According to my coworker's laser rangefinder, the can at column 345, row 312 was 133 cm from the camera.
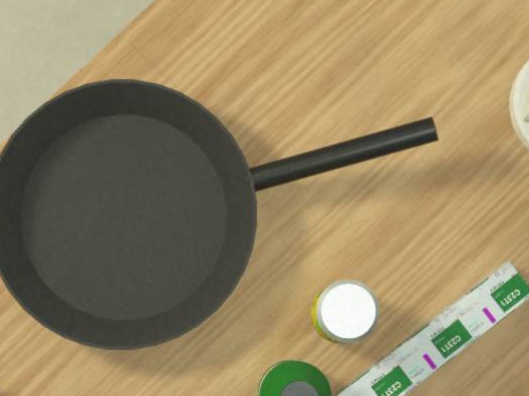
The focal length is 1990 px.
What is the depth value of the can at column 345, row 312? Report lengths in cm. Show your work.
Depth = 133.0 cm, as given
Answer: 133.0 cm
